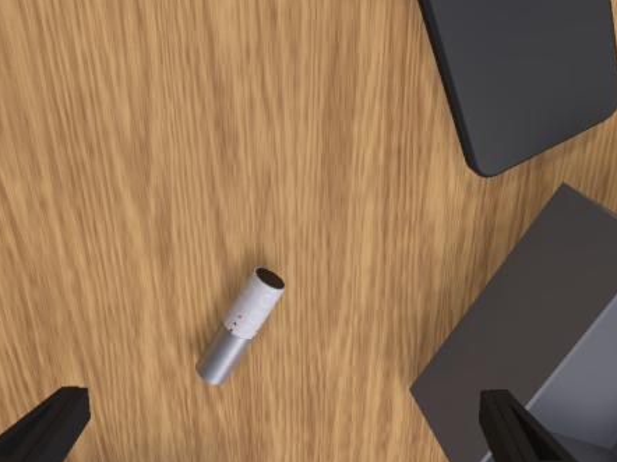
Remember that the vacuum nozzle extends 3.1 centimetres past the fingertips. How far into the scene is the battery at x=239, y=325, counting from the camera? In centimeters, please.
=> about 24.6 centimetres
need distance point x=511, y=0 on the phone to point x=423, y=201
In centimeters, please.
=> about 8.5 centimetres
